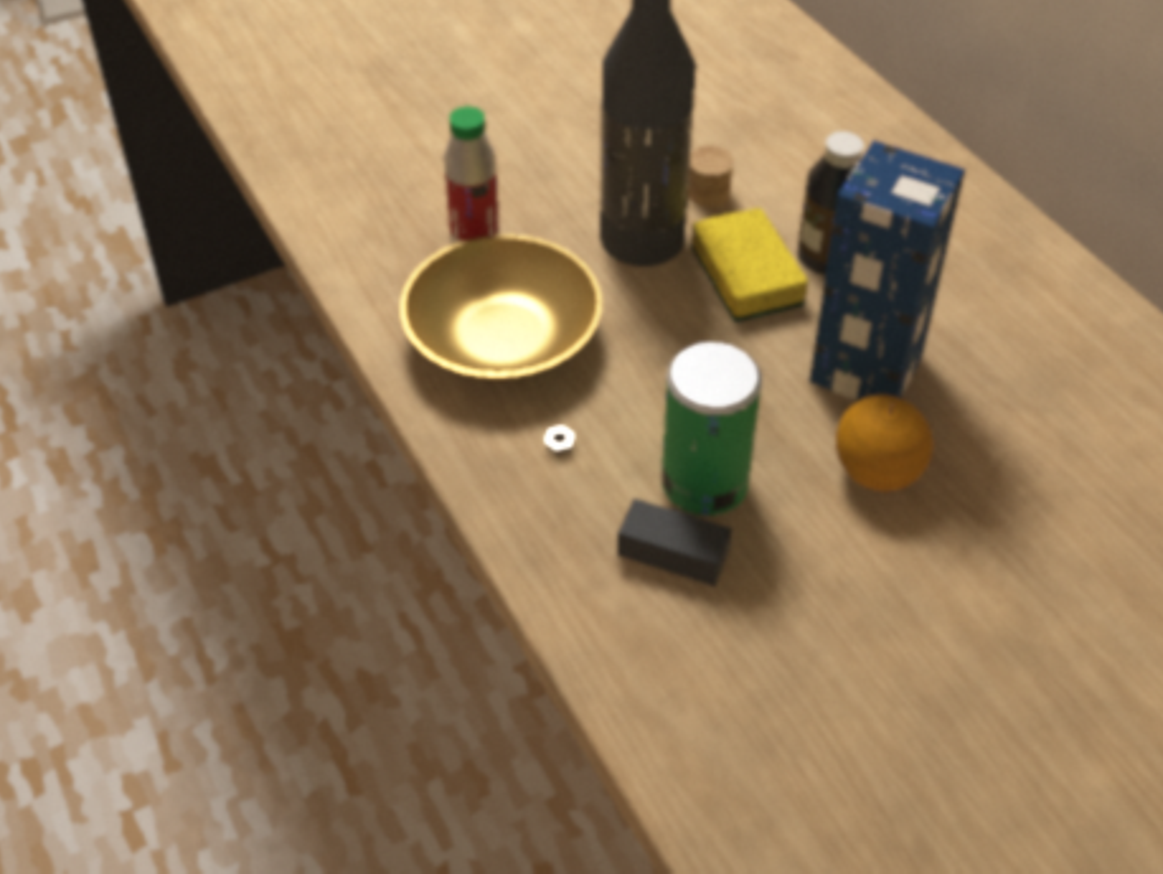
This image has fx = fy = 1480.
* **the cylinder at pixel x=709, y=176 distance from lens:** 52 in
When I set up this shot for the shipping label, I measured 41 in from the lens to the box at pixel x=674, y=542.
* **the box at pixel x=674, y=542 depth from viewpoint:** 41 in
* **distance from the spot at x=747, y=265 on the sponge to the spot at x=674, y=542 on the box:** 11 in
